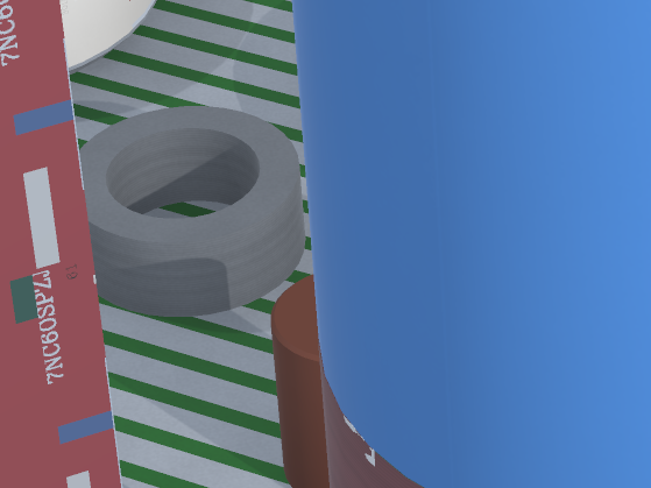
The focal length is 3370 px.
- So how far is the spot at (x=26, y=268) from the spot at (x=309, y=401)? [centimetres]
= 9.6
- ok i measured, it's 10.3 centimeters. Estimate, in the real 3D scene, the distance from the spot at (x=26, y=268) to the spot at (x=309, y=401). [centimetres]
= 10.3
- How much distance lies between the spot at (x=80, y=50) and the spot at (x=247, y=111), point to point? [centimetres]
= 4.4
